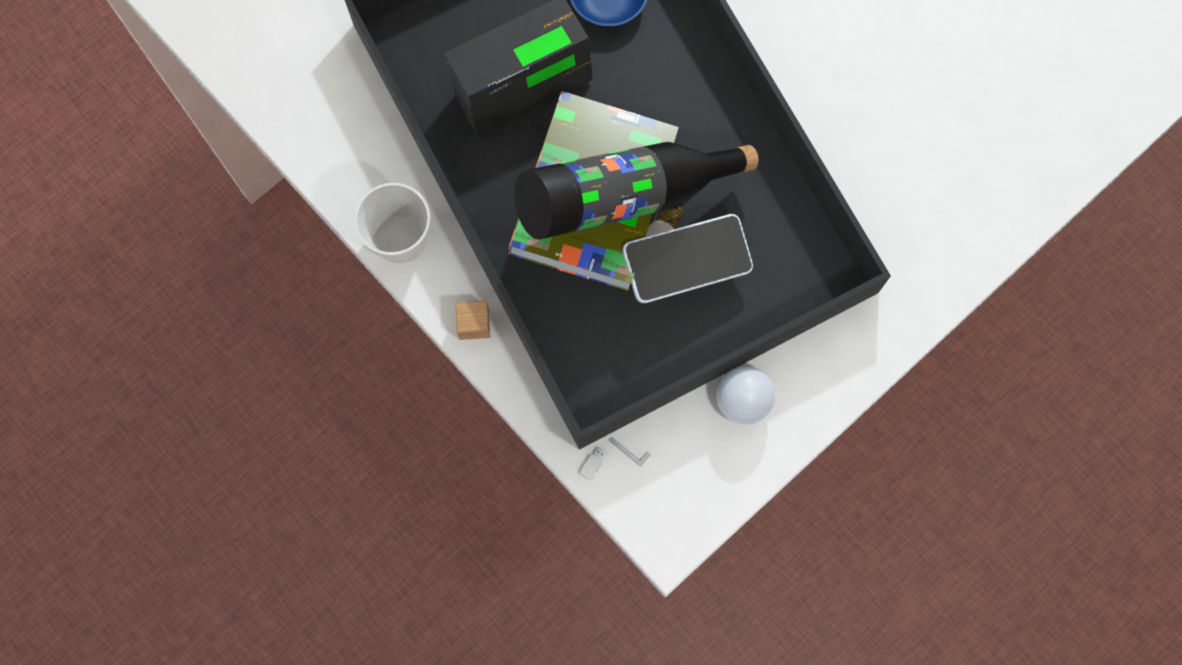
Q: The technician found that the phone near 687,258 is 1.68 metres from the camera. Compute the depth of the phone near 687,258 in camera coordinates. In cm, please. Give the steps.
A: Distance ≈ 168.0 cm (as stated)
Answer: 168.0 cm
